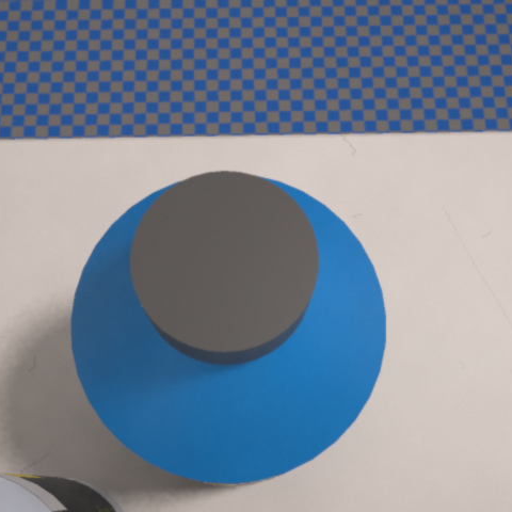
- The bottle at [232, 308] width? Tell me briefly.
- It's about 2.6 in across.
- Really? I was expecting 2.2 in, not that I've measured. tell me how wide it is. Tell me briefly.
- Maybe 2.6 in.
